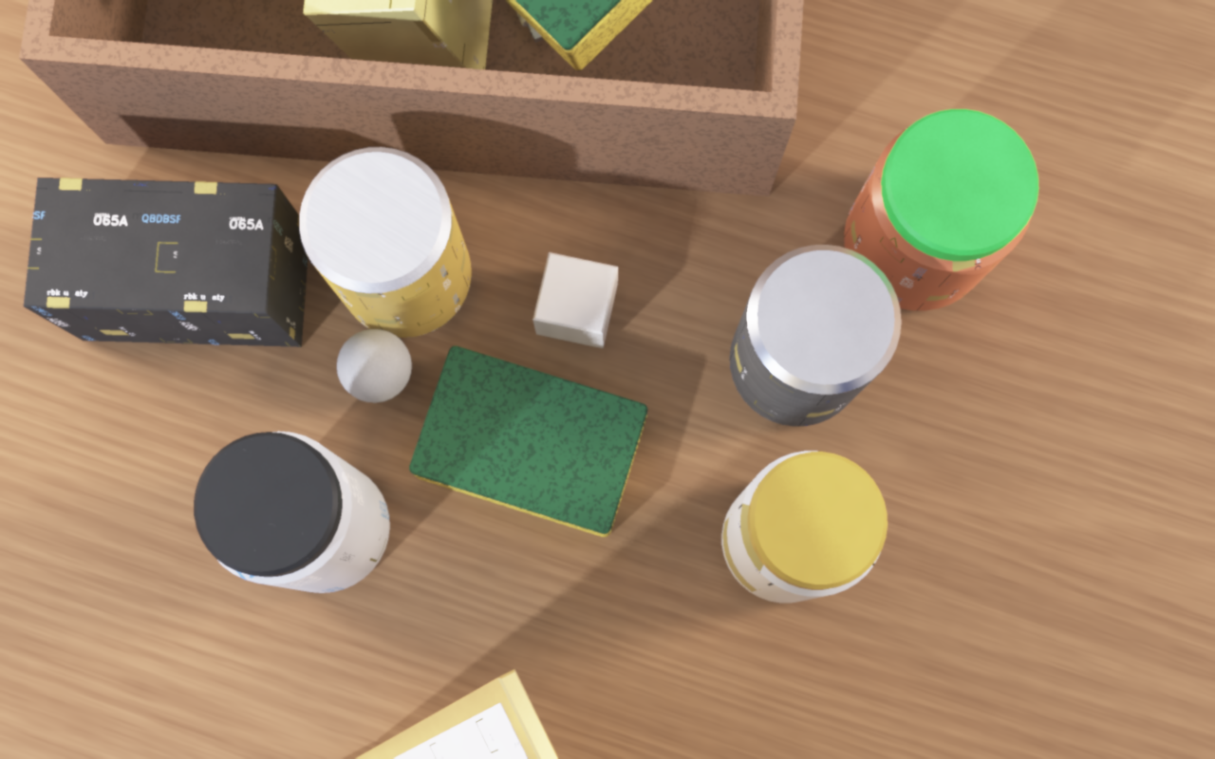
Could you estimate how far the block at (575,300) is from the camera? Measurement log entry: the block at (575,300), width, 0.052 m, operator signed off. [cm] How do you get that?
Actual size = 5.2 cm (your figure)
Edge pixels: (539, 292), (611, 308)
Size in pixels = √((611 - 539)² + (308 - 292)²) = 74 px
Focal length ≈ 1400 px
Distance = focal length · actual size / size in pixels = 1400 · 5.2 / 74 = 98.4 cm
